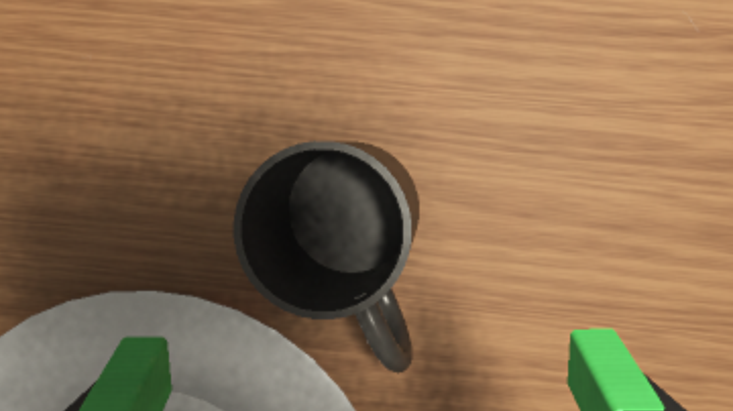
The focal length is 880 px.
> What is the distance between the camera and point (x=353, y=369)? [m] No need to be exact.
roughly 0.44 m
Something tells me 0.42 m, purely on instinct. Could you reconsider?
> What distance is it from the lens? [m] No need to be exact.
roughly 0.44 m
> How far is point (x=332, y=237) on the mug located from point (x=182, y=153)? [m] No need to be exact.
roughly 0.09 m
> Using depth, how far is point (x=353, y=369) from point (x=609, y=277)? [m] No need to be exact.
roughly 0.13 m
